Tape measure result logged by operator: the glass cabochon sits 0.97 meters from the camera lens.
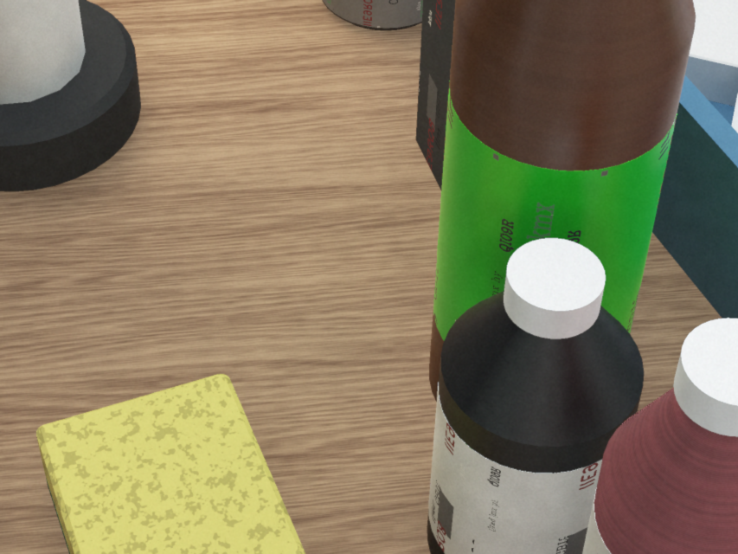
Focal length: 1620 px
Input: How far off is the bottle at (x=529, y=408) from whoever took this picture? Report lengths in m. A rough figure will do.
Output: 0.5 meters
